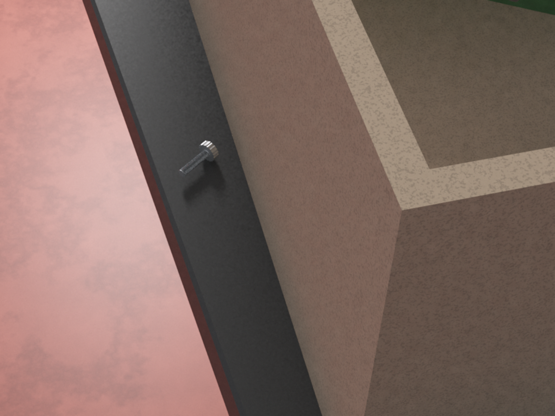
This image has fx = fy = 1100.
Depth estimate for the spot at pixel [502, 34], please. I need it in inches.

approximately 22.8in

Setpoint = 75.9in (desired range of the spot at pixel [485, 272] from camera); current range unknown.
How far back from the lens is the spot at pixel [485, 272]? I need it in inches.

approximately 12.4in

